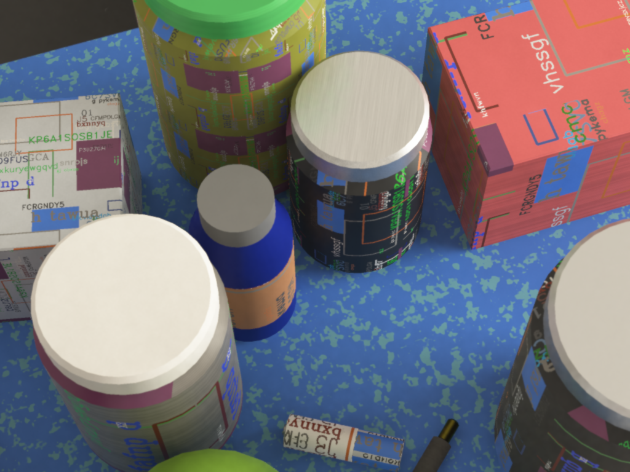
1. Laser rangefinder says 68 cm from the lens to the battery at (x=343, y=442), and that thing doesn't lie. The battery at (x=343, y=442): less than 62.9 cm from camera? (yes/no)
no
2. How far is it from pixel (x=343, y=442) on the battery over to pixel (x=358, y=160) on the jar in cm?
15.2
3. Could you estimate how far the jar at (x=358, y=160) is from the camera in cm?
63.2
